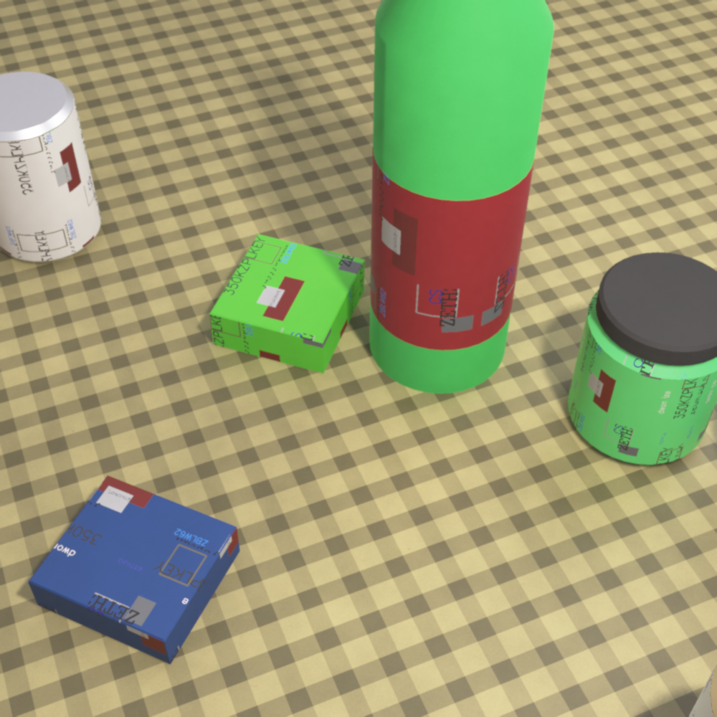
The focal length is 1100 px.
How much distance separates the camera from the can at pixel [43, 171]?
The scene depth at the can at pixel [43, 171] is 706 mm.

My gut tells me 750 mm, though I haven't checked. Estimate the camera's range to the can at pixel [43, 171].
The can at pixel [43, 171] is at a depth of 706 mm.

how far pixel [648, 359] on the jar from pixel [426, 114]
Measured in 3D, the distance from pixel [648, 359] on the jar to pixel [426, 114] is 177 mm.

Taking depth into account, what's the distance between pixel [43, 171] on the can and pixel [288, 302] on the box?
Taking depth into account, pixel [43, 171] on the can and pixel [288, 302] on the box are 179 mm apart.

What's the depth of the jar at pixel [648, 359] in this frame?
The range from the camera to the jar at pixel [648, 359] is 584 mm.

